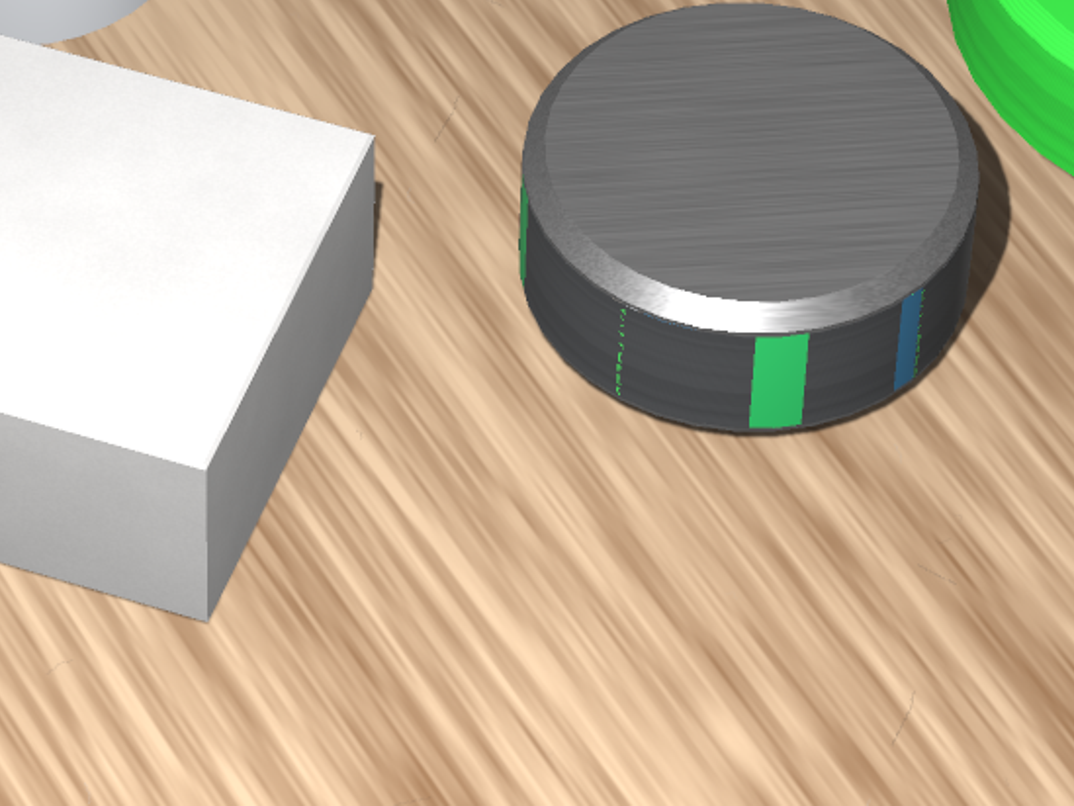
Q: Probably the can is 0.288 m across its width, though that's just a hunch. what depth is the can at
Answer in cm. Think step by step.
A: Real size ≈ 8.4 cm
Edge pixels: (520, 191), (971, 241)
Size in the image = √((971 - 520)² + (241 - 191)²) = 454 px
Focal length ≈ 6440 px
Depth = focal length × real size / size in the image = 6440 × 8.4 / 454 = 119.2 cm
